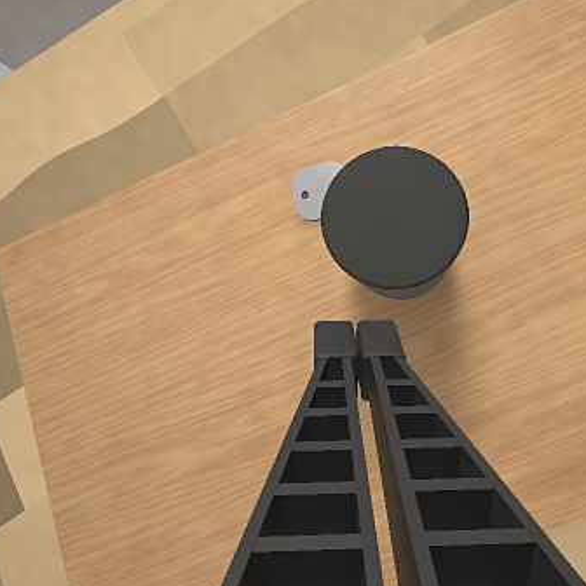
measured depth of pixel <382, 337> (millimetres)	112
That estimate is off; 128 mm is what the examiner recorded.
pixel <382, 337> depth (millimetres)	128
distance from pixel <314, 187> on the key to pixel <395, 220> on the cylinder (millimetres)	100
